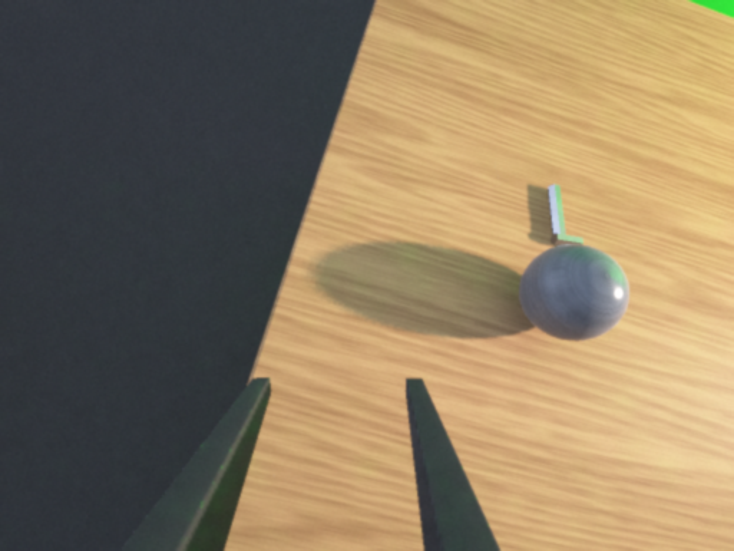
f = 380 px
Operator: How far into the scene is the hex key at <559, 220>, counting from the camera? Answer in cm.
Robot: 26.5 centimeters
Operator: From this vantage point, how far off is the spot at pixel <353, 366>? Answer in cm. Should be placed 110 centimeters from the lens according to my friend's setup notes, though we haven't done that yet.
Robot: 21.2 centimeters
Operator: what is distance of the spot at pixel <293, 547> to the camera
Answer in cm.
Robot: 17.9 centimeters
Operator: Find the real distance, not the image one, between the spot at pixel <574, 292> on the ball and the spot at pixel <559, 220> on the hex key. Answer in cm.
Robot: 8.8 centimeters
